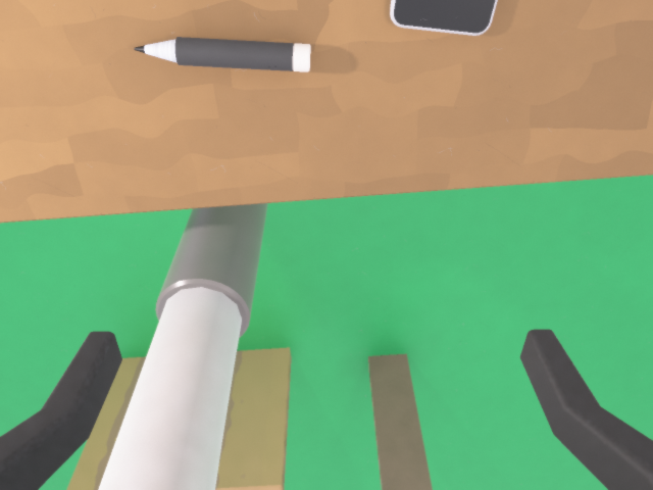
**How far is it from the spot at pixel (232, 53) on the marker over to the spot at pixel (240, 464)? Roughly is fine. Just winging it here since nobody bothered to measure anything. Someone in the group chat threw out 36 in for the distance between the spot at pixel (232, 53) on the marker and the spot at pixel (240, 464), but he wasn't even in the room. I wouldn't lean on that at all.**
I get 49 in.

